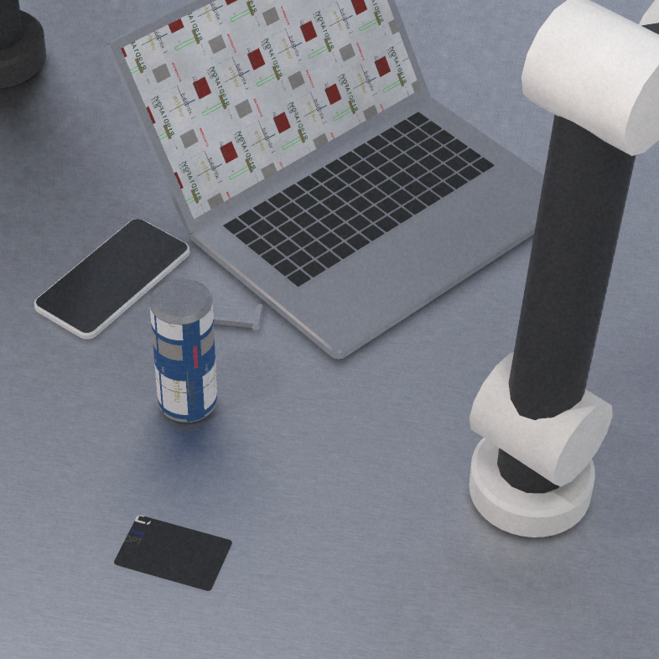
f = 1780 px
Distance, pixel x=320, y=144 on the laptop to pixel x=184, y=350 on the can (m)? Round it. 0.4 metres
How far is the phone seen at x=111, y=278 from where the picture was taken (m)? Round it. 1.7 metres
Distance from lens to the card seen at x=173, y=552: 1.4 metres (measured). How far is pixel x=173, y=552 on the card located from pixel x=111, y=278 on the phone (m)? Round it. 0.3 metres
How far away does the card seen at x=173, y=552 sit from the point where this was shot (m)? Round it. 1.4 metres
